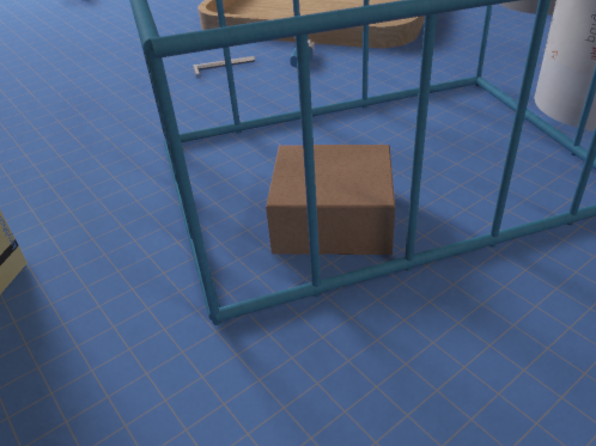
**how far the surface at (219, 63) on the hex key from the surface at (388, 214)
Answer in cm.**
approx 28.8 centimetres

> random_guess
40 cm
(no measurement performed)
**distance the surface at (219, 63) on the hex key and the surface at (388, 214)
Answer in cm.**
That's roughly 28.8 centimetres.

